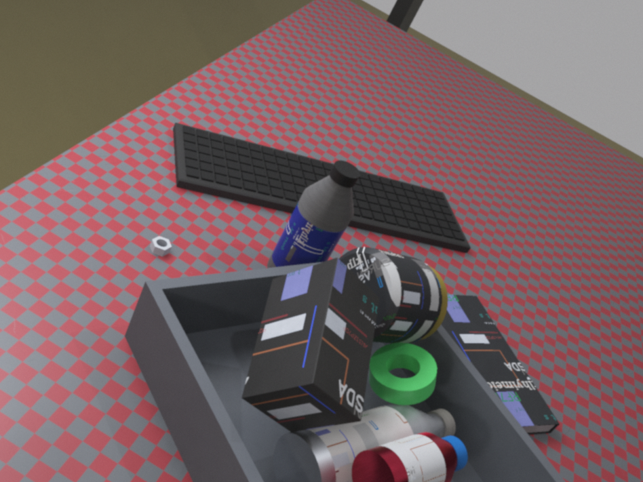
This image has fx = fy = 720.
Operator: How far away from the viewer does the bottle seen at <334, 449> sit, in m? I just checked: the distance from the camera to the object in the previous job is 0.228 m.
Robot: 0.587 m.
